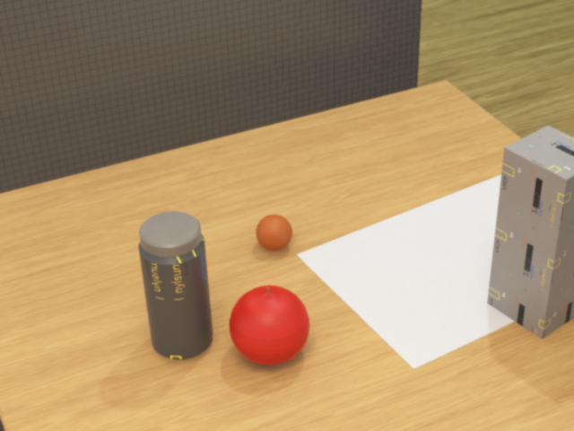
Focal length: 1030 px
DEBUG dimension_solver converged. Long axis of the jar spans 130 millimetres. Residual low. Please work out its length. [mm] 130 millimetres.
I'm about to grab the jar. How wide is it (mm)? 52 millimetres.
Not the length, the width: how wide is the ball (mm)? 35 millimetres.
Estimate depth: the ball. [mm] 992 millimetres.
